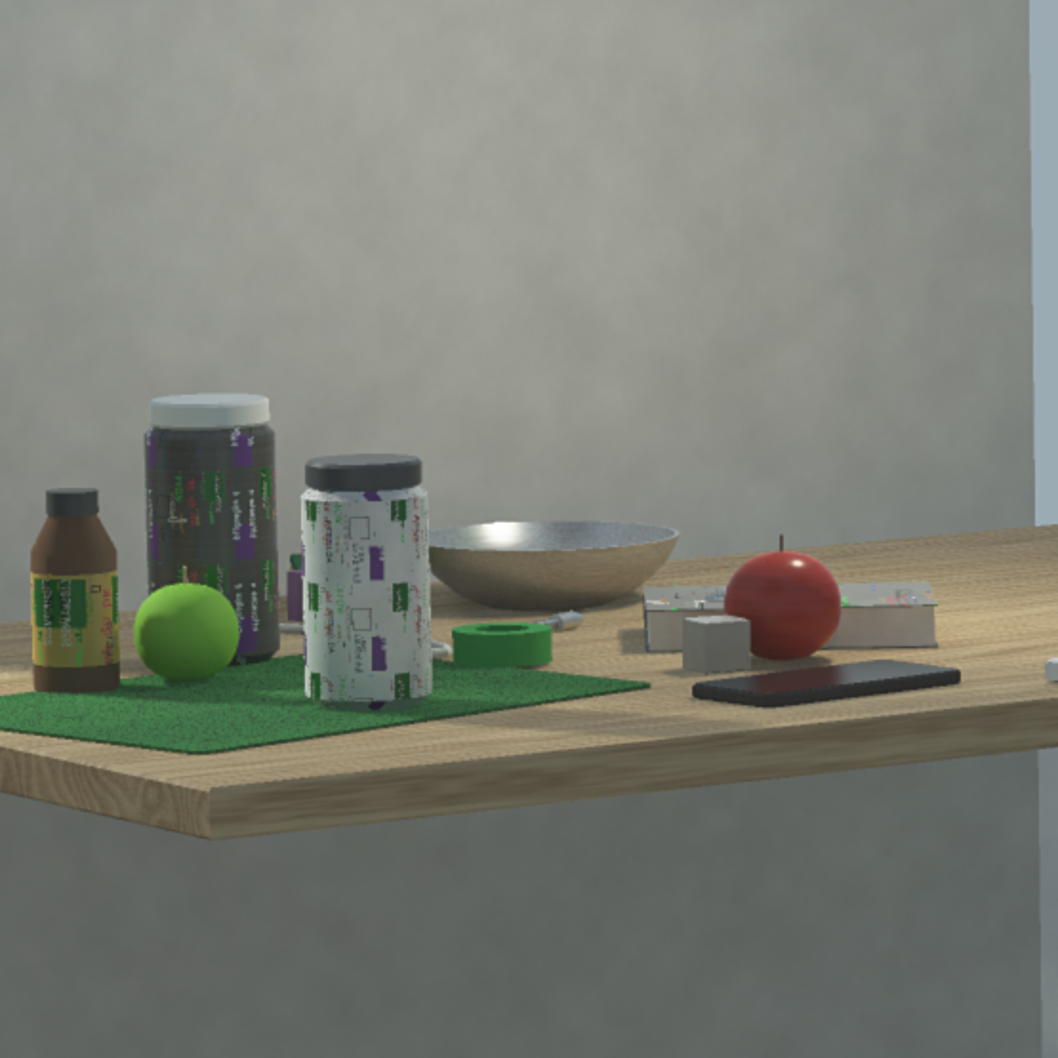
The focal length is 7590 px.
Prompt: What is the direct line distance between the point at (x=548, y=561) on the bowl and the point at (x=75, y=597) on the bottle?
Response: 0.42m

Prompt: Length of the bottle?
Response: 0.12m

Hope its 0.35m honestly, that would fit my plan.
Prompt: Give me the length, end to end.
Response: 0.12m

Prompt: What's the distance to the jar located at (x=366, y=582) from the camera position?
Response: 4.17m

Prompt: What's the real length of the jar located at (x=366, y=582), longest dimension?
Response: 0.14m

